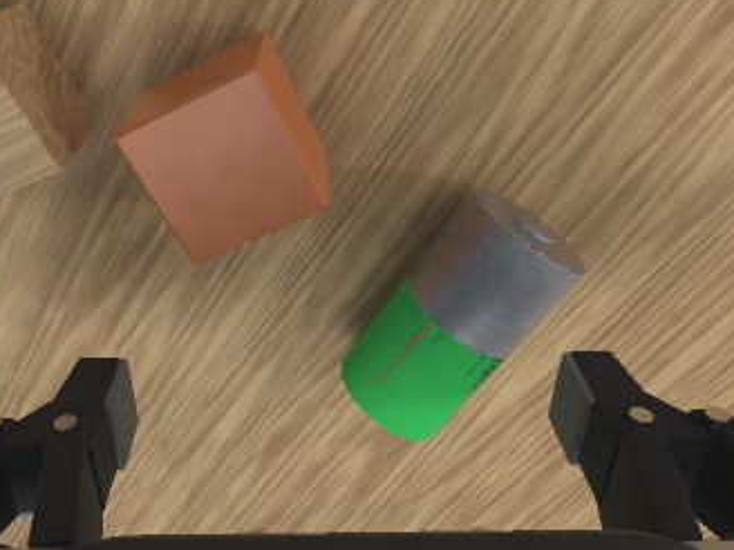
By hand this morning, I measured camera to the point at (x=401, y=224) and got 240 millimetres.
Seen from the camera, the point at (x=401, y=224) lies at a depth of 240 millimetres.
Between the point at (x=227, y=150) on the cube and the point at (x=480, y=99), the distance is 86 millimetres.
